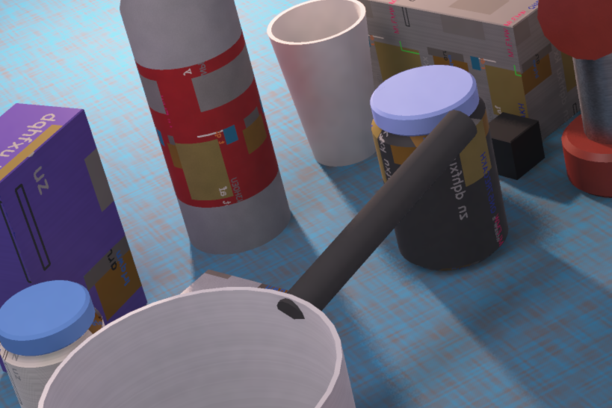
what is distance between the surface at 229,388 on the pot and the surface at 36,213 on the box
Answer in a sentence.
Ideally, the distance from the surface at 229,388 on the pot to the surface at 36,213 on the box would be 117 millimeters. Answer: A string stretched from the surface at 229,388 on the pot to the surface at 36,213 on the box would measure 166 millimeters.
